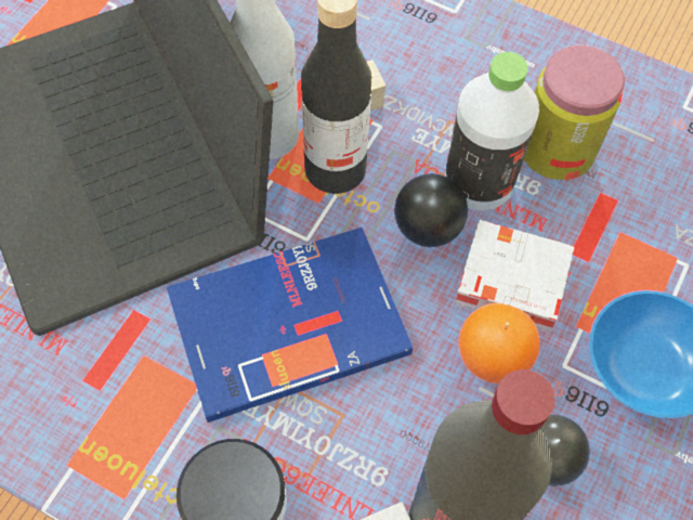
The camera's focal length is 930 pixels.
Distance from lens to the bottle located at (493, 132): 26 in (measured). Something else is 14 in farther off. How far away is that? 40 in
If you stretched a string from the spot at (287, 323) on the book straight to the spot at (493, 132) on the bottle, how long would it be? About 8 in
